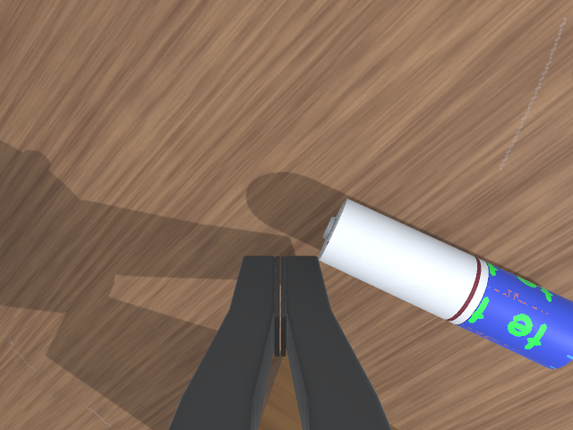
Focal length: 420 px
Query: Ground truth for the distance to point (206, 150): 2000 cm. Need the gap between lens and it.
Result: About 12.3 cm, going by the photo. Is 2000 cm a typo?
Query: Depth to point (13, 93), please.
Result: 13.1 cm
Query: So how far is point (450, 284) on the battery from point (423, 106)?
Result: 4.5 cm
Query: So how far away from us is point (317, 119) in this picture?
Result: 11.4 cm
